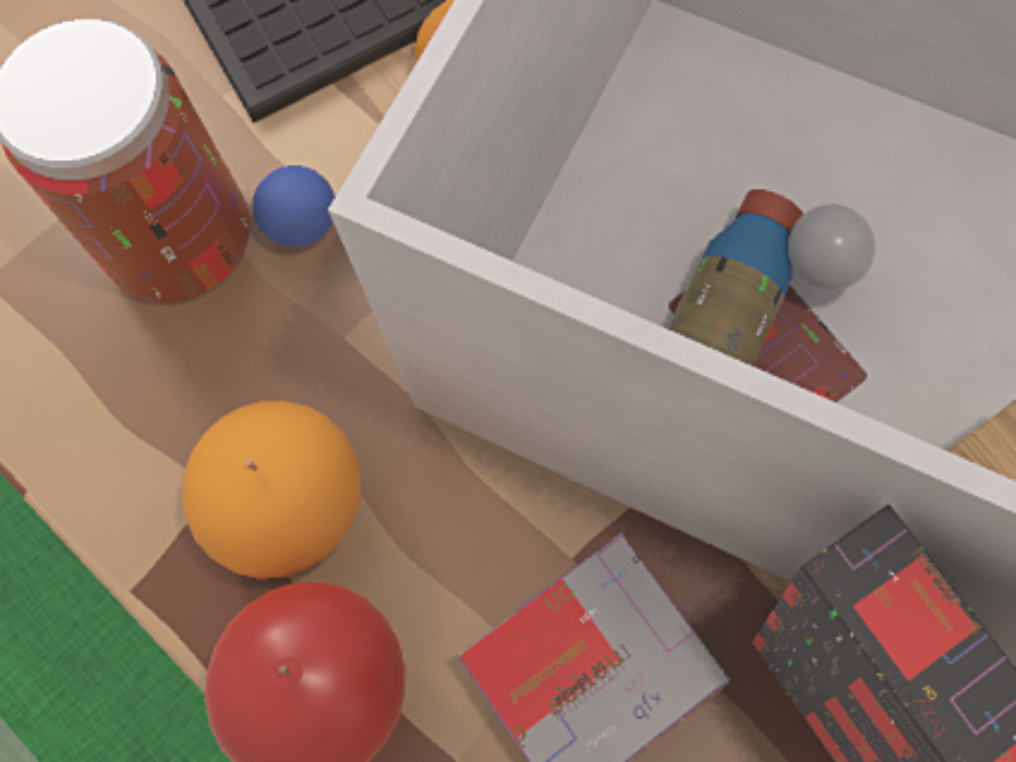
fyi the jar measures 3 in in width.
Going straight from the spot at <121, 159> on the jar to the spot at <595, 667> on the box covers 12 in.
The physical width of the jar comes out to 3 in.
